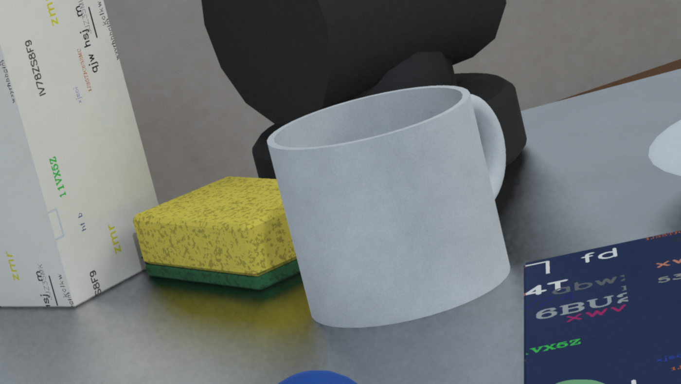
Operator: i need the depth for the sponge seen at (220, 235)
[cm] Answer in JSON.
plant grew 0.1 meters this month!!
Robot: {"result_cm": 97}
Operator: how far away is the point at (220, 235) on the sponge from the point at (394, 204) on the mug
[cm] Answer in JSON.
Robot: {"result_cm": 13.9}
